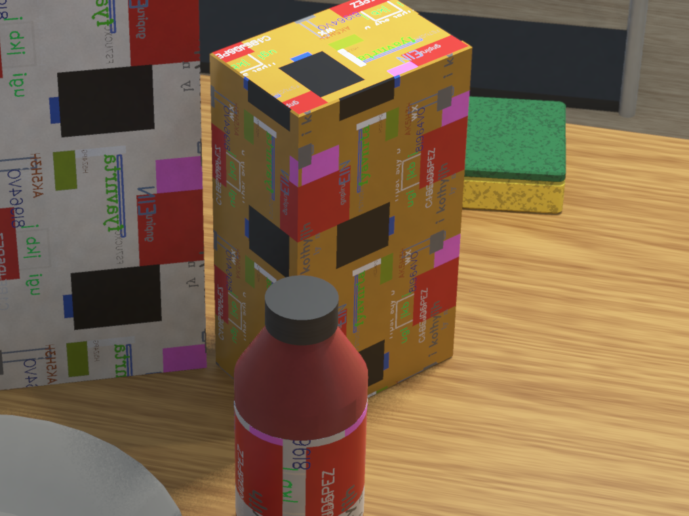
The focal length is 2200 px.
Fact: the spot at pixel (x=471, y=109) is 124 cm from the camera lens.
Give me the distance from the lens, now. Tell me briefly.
The depth of the spot at pixel (x=471, y=109) is 124 cm.
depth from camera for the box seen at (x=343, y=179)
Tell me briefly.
Seen from the camera, the box seen at (x=343, y=179) lies at a depth of 98.5 cm.
